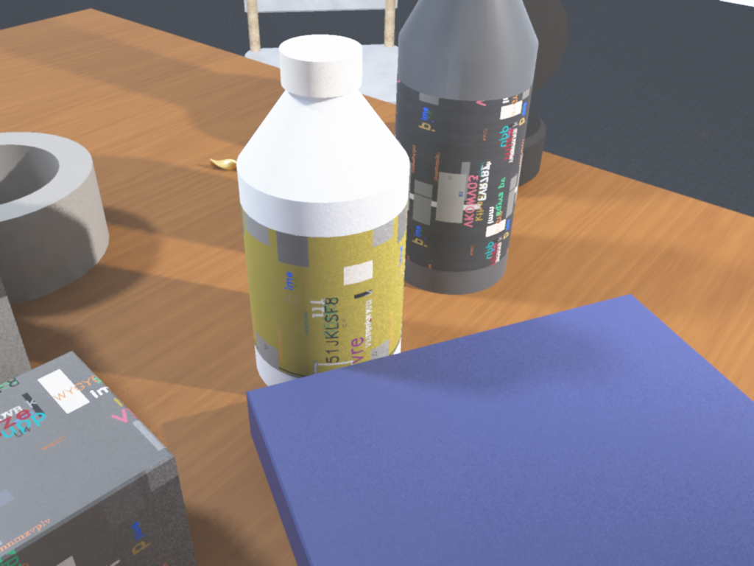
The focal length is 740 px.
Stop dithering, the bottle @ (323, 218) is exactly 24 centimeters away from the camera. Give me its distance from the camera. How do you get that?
Depth ≈ 24.0 cm (from the question)
No estimate is needed, so the answer is 24.0 cm.
